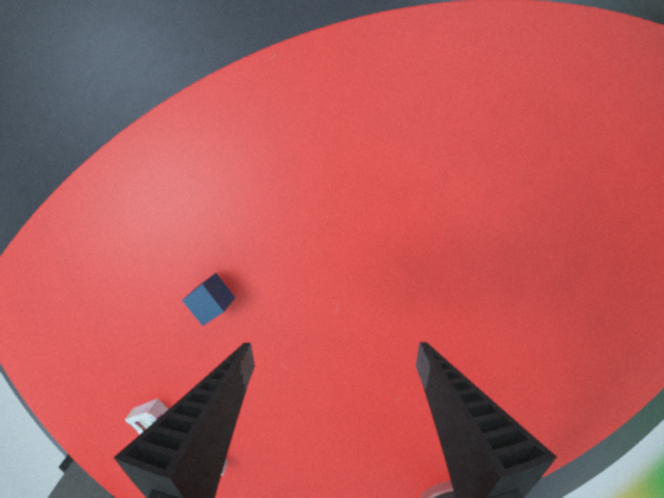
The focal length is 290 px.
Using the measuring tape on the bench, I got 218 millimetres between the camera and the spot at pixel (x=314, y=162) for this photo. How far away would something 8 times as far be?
1744 millimetres
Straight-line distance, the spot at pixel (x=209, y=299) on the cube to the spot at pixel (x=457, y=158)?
approx. 236 millimetres
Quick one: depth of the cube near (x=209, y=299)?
approx. 221 millimetres
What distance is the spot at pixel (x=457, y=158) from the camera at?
approx. 213 millimetres
